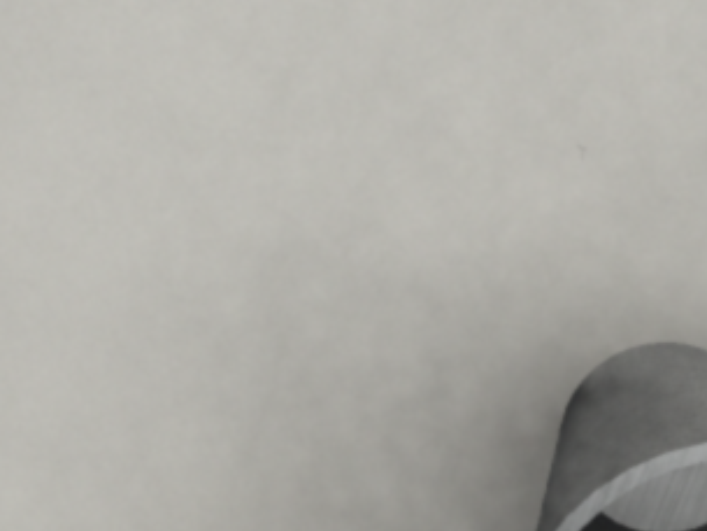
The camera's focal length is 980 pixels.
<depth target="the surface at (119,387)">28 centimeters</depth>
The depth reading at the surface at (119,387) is 28 centimeters.
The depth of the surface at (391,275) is 26 centimeters.
